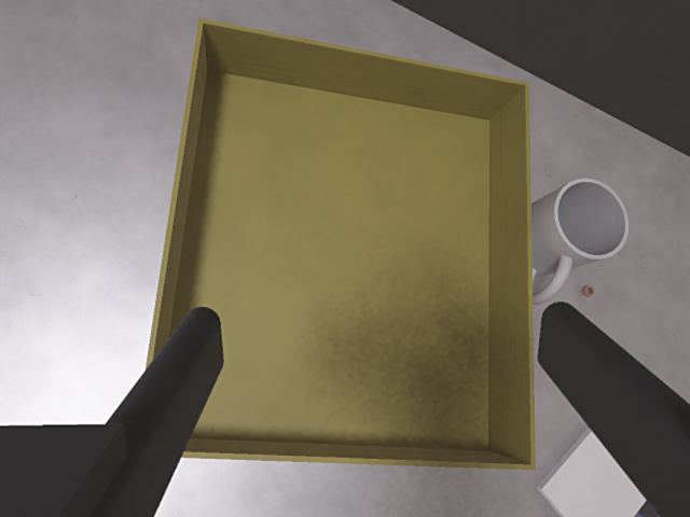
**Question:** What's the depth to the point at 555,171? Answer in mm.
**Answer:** 498 millimetres.

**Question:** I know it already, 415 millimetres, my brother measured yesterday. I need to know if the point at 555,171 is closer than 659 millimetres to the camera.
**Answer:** Yes.

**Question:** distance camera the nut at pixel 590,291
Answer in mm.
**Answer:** 397 millimetres.

